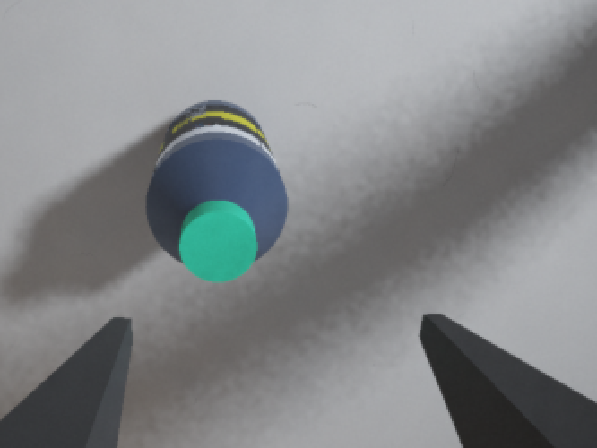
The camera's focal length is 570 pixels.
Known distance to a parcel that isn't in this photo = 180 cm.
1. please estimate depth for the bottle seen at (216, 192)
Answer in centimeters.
23.1 cm
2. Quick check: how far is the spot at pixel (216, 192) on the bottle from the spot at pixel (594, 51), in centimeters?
30.3 cm
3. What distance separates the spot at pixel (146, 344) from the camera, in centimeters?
39.6 cm
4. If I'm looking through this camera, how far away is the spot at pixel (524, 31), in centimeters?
35 cm
